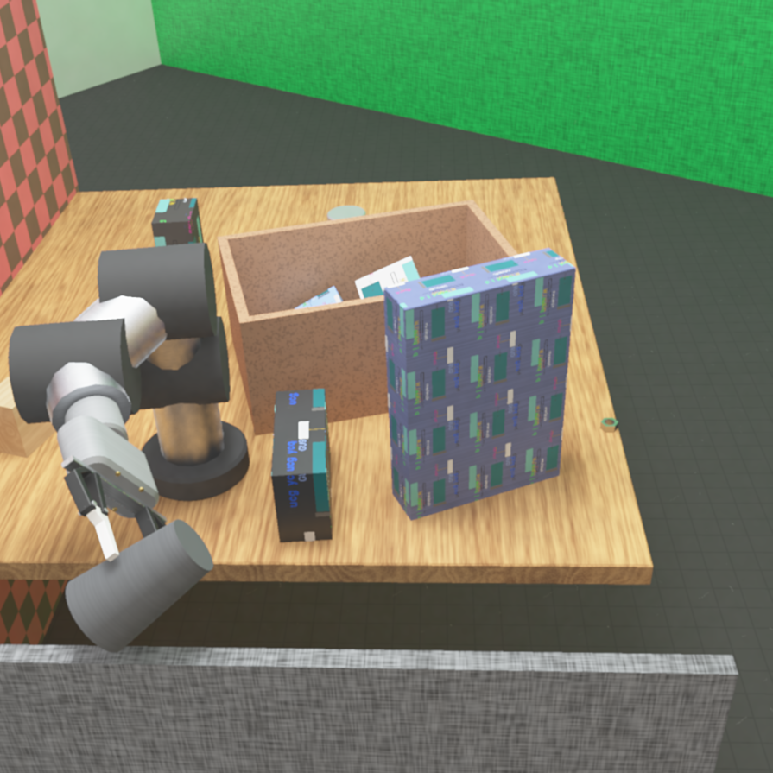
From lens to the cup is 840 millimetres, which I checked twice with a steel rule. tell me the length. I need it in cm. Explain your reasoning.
Distance from the camera ~ 84.0 cm (as stated)
Opposite edges: (79, 625), (208, 550)
Size in pixels = sqrt((208 - 79)**2 + (625 - 550)**2) = 149 px
Focal length ~ 1000 px
True size = distance from the camera * size in pixels / focal length = 84.0 * 149 / 1000 = 12.5 cm
